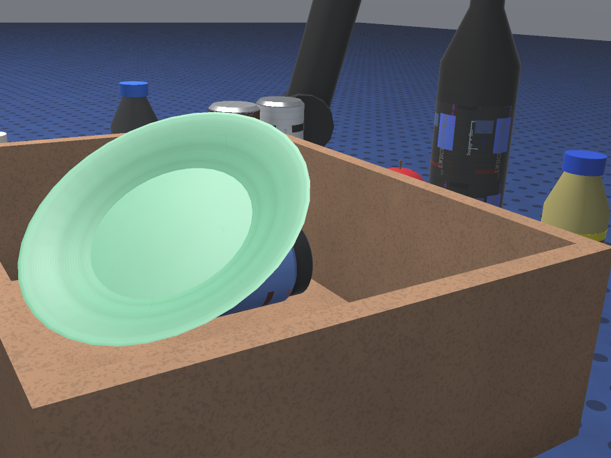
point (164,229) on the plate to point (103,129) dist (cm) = 81
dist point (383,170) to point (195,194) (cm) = 14
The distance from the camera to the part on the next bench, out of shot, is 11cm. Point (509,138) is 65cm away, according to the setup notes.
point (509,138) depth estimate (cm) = 65
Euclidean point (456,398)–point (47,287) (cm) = 28
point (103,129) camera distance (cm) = 122
